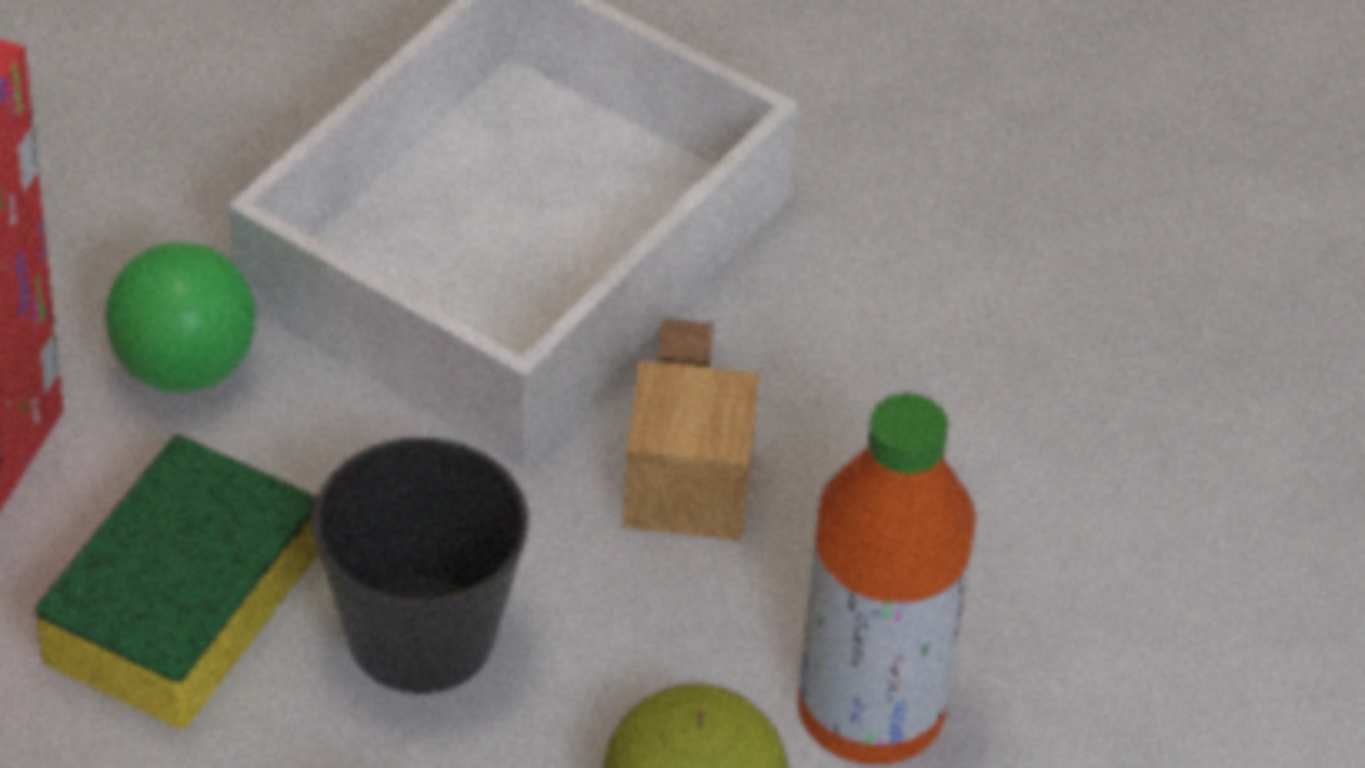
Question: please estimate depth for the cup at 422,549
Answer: About 5.7 feet.

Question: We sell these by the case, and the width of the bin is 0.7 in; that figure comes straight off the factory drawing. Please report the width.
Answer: About 0.7 feet, going by the photo. Is 0.7 in a typo?

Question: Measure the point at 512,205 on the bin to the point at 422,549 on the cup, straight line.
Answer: About 0.7 feet.

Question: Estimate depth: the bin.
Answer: About 6.2 feet.

